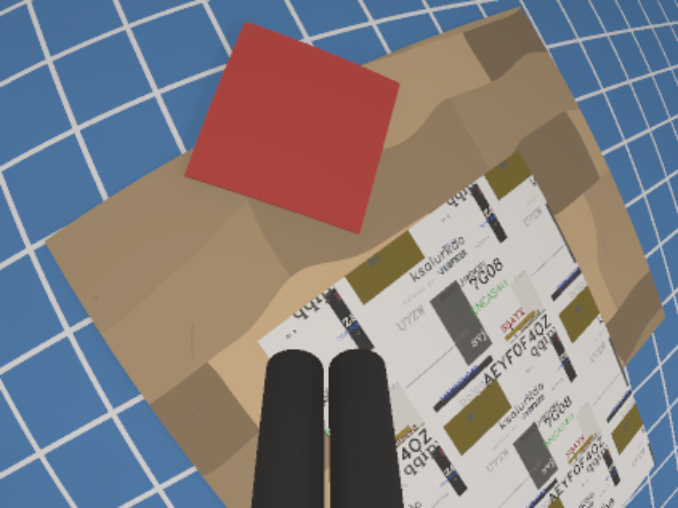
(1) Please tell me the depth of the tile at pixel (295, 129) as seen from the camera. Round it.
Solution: The depth is 0.26 m.
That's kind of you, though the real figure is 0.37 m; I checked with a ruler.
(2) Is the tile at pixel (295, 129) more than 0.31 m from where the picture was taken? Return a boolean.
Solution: true
